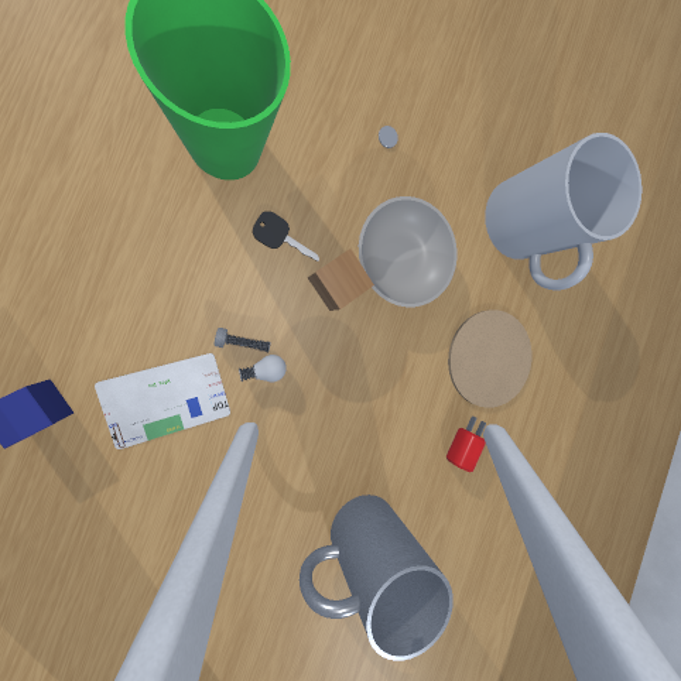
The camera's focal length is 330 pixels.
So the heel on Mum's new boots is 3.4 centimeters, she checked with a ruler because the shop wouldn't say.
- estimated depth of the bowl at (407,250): 30.7 centimeters.
